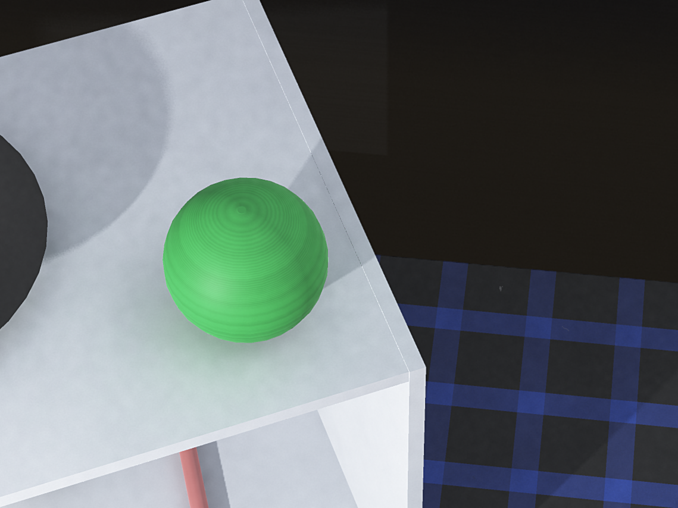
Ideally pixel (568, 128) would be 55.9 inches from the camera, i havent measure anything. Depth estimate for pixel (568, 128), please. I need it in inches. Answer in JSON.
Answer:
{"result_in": 52.9}
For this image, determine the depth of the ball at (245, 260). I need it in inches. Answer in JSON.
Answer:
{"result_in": 36.7}
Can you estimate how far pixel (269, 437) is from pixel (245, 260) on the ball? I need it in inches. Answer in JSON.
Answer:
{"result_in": 11.4}
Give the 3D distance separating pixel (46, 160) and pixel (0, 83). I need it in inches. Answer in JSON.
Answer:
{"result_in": 2}
